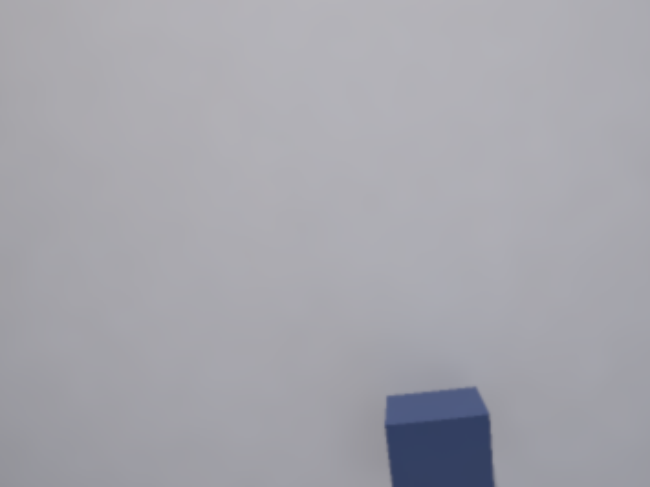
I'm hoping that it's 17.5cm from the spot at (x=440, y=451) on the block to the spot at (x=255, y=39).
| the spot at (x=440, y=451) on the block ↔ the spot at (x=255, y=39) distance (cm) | 15.2 |
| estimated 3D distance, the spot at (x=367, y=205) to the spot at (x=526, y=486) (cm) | 11.7 |
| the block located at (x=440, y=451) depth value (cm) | 15.5 |
